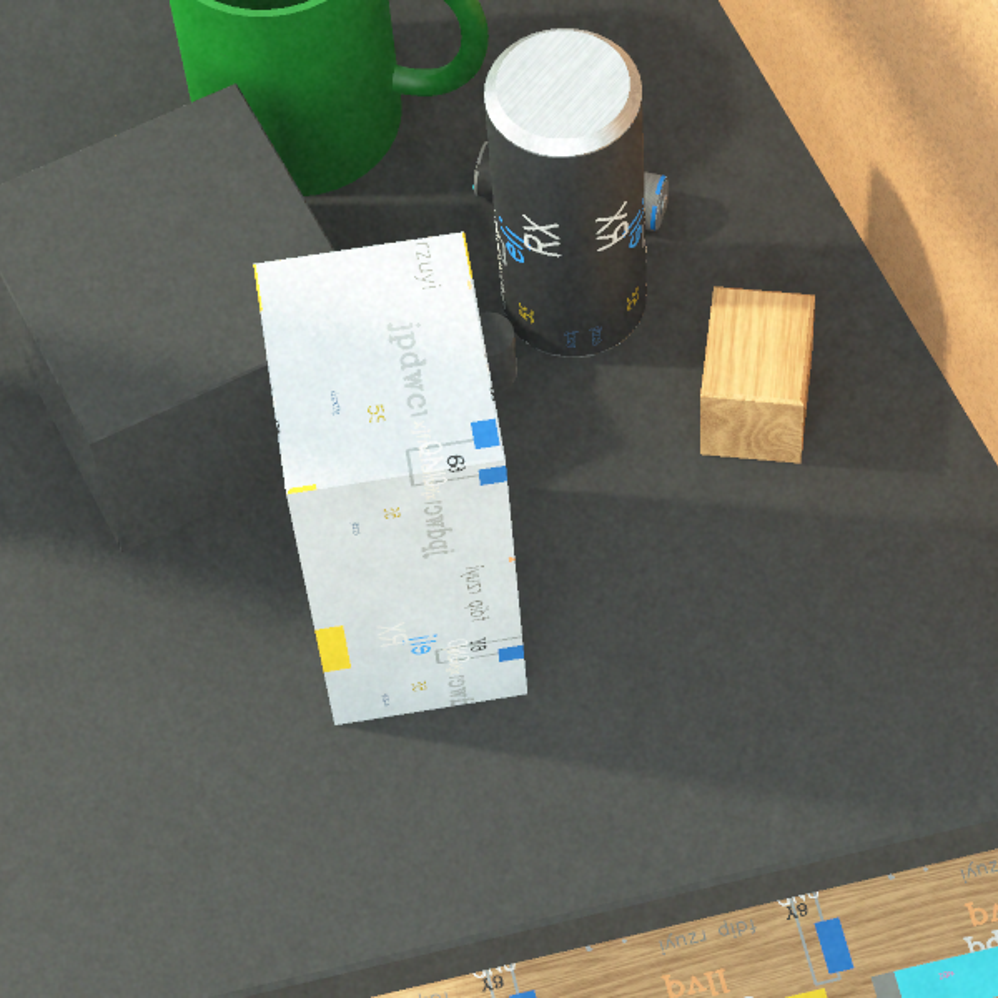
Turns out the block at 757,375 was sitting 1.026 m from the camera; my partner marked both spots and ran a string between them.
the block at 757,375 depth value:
1.026 m
